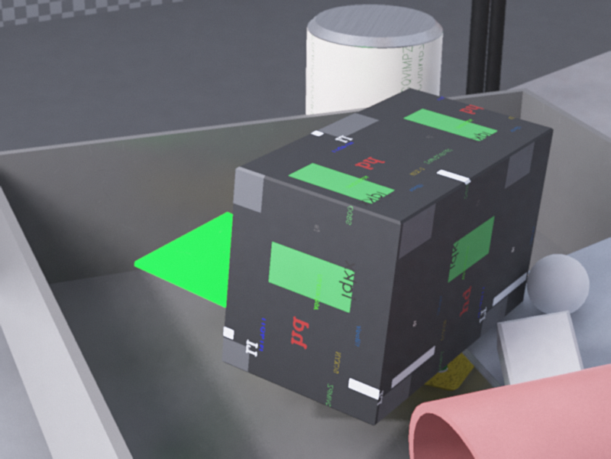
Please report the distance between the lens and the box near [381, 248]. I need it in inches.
17.2 inches
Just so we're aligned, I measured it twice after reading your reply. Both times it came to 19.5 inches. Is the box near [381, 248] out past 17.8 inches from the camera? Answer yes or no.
yes
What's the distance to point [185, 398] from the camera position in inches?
25.6 inches
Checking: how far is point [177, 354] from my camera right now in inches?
27.2 inches
